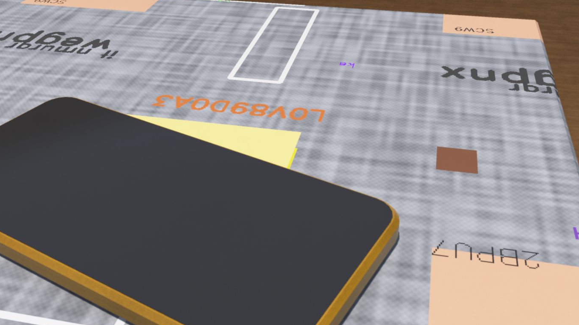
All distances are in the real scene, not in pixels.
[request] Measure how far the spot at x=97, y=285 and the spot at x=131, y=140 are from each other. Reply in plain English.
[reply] It's about 6.7 cm.
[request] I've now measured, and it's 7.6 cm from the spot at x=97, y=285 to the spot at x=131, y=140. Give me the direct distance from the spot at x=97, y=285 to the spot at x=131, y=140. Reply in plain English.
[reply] That's given as 7.6 cm.
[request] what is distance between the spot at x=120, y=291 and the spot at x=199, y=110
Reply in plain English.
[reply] I get 11.8 cm.
